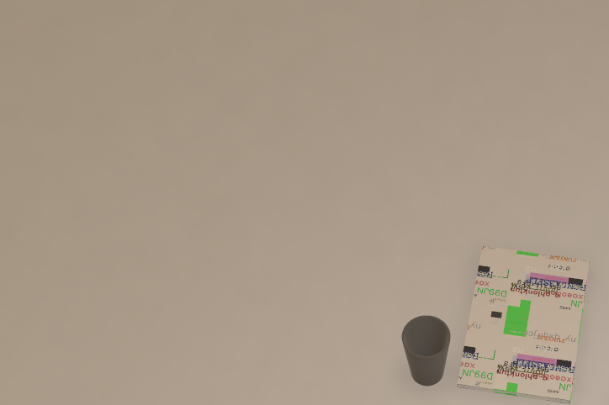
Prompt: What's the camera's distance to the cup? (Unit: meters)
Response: 2.16 metres

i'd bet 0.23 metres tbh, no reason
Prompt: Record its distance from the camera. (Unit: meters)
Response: 2.16 metres

